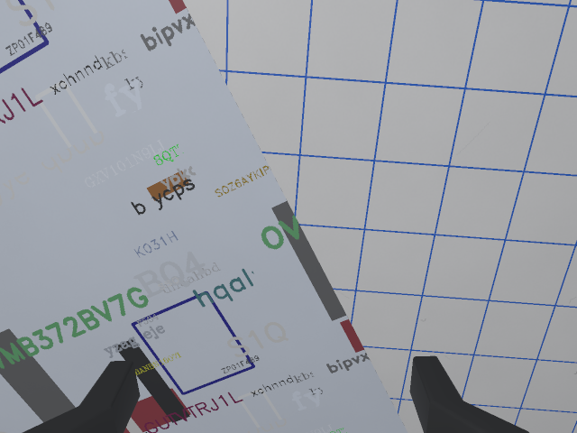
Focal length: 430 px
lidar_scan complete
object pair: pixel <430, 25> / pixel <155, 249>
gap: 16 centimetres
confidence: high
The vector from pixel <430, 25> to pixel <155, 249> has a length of 16 centimetres.
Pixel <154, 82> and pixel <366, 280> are 14 centimetres apart.
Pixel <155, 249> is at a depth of 21 centimetres.
